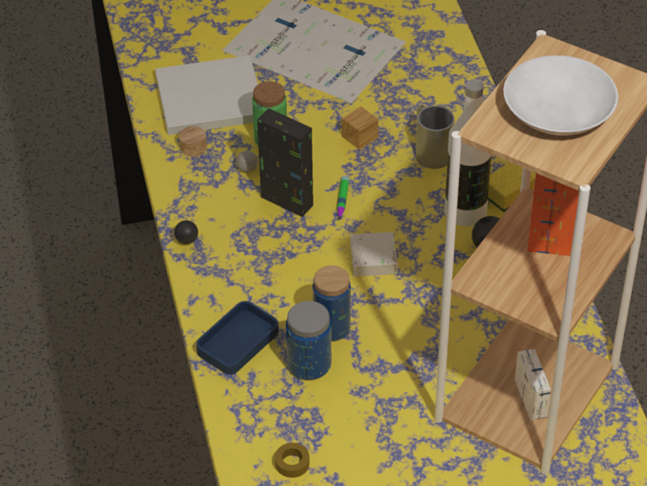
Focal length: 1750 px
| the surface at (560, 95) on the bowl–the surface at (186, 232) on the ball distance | 0.88 metres |
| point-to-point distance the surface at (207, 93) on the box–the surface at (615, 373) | 0.97 metres |
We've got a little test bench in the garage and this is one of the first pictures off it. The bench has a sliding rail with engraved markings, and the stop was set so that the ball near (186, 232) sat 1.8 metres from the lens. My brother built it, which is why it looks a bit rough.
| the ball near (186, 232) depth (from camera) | 1.8 metres |
